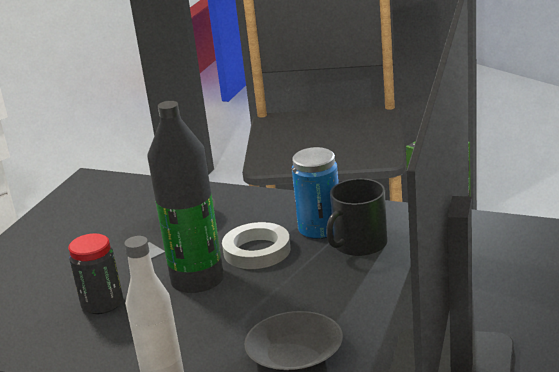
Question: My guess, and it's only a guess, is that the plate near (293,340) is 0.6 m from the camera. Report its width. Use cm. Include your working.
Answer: Depth ≈ 152.1 cm
Edges: (244, 347), (342, 334)
Size in pixels = √((342 - 244)² + (347 - 334)²) = 99 px
Focal length ≈ 1040 px
Real size = depth · size in pixels / focal length = 152.1 · 99 / 1040 = 14.5 cm
